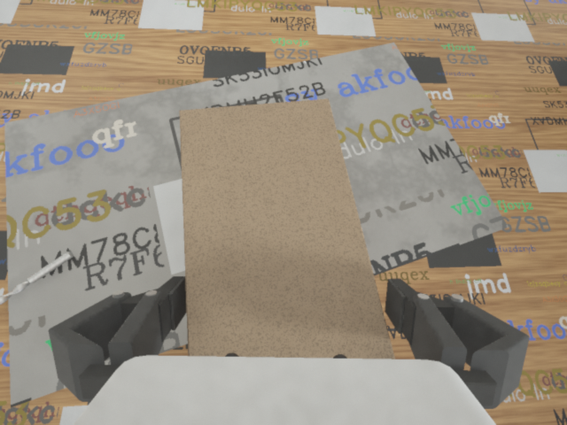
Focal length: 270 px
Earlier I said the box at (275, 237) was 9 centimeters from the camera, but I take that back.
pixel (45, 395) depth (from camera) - 16 centimeters
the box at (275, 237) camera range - 14 centimeters
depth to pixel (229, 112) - 17 centimeters
